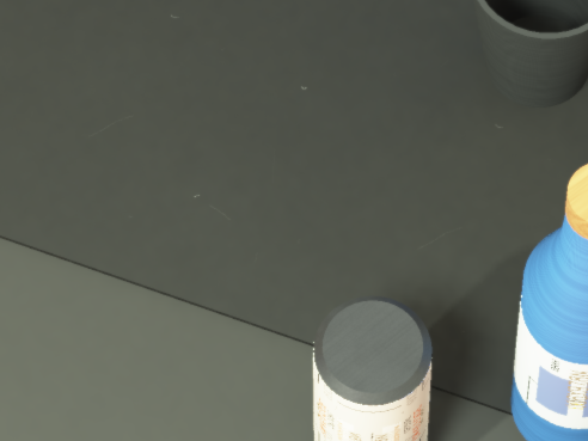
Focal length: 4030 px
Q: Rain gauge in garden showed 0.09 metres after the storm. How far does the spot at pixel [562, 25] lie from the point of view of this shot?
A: About 2.01 metres
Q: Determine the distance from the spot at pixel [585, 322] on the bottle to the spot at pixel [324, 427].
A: About 0.14 metres
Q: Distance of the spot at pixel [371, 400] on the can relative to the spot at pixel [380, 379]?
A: About 0.01 metres
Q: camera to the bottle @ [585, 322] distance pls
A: About 1.78 metres
